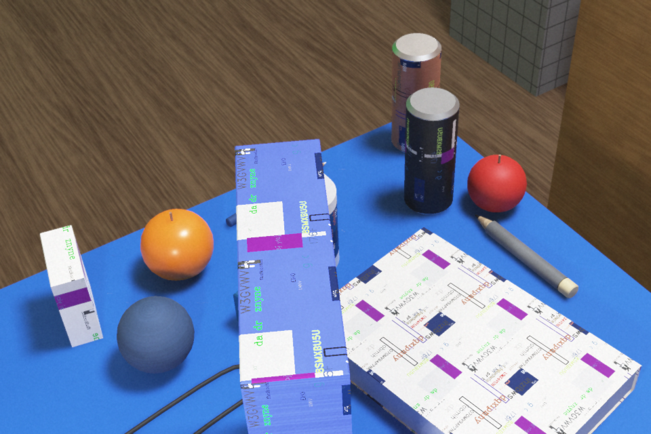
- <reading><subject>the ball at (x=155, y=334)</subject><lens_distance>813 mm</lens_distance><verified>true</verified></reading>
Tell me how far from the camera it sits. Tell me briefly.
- Relative to the camera, the ball at (x=155, y=334) sits at a depth of 813 mm.
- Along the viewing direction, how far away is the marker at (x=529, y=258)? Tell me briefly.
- Along the camera's viewing axis, the marker at (x=529, y=258) is 927 mm out.
